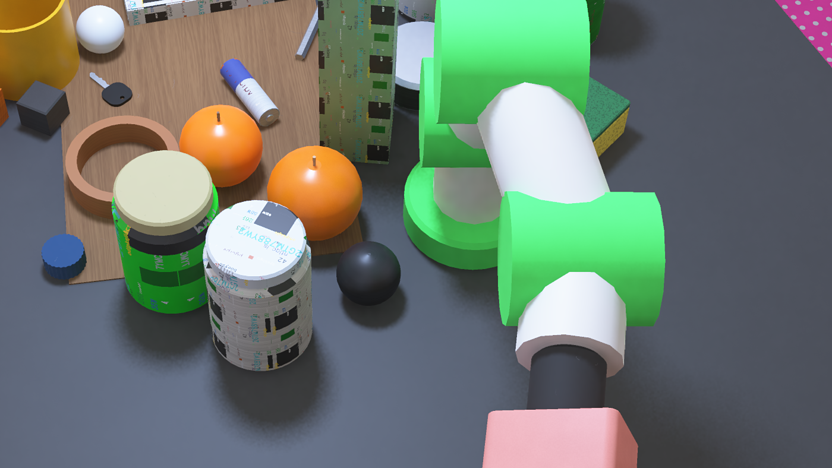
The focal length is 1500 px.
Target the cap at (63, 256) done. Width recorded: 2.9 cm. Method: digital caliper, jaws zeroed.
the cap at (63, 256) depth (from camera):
106 cm.
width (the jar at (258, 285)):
6.8 cm.
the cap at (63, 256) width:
2.9 cm.
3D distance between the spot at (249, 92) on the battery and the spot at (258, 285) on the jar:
25.5 cm.
